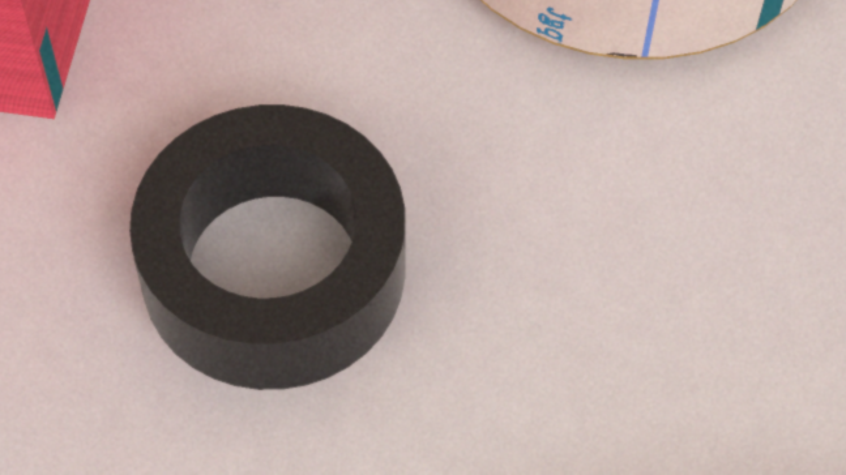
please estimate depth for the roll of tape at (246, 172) About 356 millimeters
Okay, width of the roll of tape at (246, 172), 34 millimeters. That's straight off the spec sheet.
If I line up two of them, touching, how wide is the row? 68 millimeters
